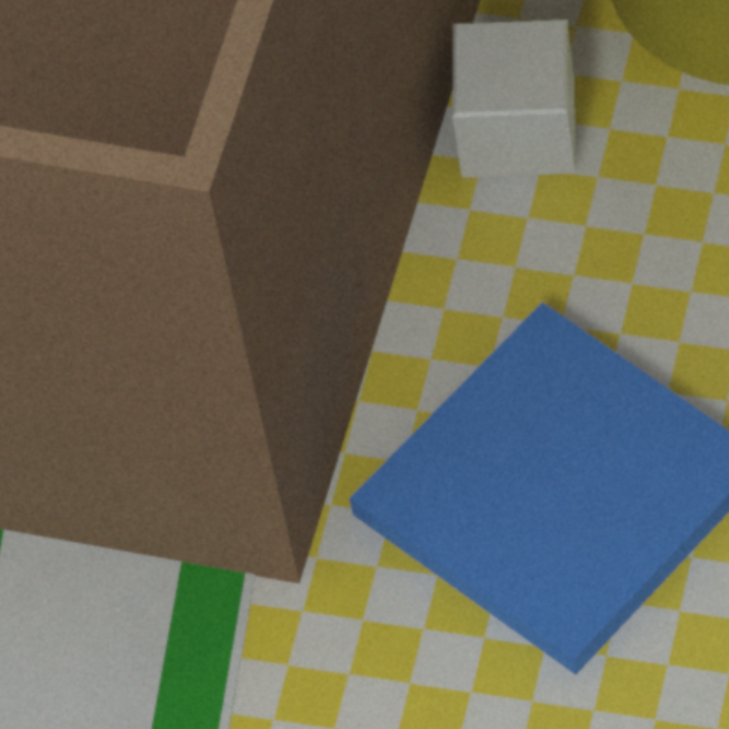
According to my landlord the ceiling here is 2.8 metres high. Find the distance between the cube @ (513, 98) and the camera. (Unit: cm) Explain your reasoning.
True size: about 3.0 cm
Endpoints: (453, 100), (574, 96)
Apparent size = sqrt((574 - 453)^2 + (100 - 96)^2) = 121 px
Focal length: about 5320 px
Distance from the camera = focal length * true size / apparent size = 5320 * 3.0 / 121 = 131.9 cm
